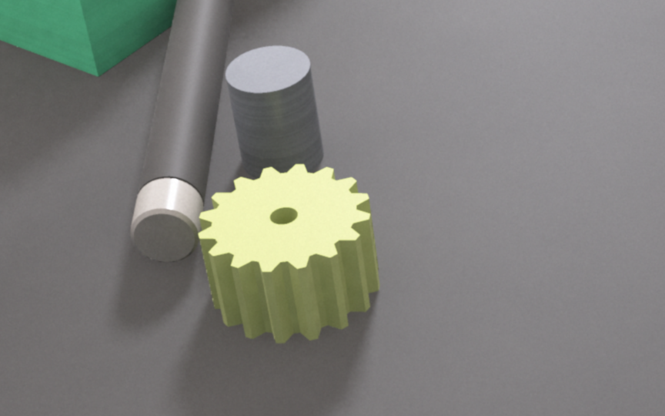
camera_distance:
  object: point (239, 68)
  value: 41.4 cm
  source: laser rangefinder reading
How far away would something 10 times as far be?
414 cm
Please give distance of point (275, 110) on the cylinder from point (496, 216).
Approx. 5.9 cm
